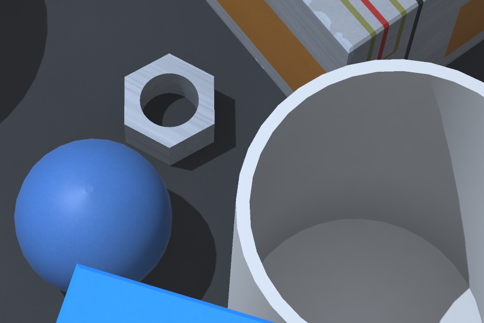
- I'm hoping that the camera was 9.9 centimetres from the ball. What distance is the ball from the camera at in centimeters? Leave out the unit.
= 42.3
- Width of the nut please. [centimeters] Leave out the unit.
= 2.5
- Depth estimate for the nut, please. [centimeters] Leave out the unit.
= 47.6
